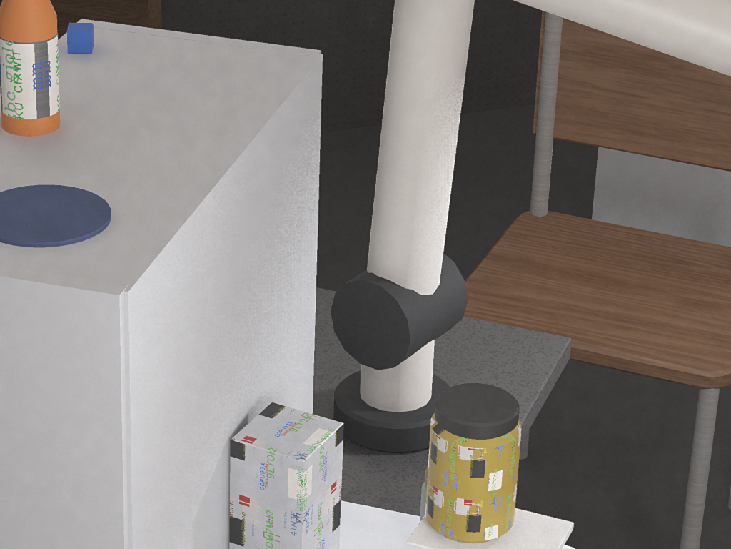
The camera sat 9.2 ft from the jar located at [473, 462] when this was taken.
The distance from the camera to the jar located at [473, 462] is 9.2 ft.
